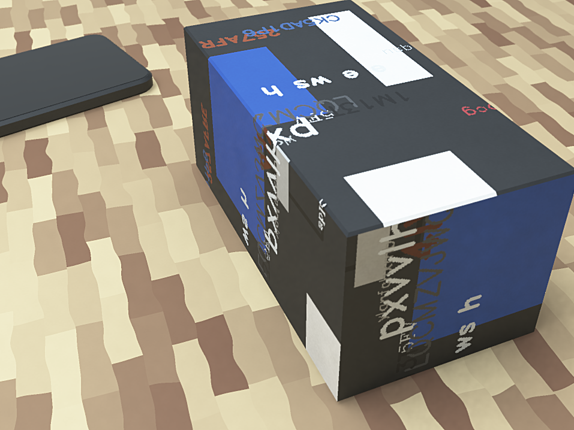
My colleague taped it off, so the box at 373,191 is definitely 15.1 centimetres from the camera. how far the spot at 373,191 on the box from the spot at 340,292 2.2 centimetres
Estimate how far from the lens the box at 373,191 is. 15.1 centimetres
